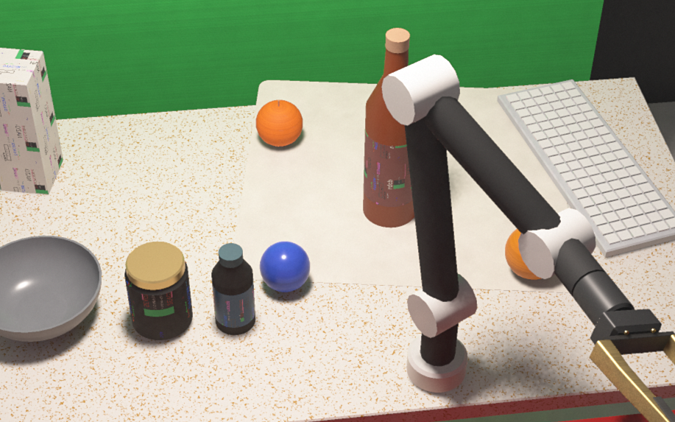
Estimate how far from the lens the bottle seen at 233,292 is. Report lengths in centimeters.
157 cm.
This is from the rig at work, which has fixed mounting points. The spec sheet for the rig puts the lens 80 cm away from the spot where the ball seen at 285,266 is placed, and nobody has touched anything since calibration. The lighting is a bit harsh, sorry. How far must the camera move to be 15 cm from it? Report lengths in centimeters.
65 cm.
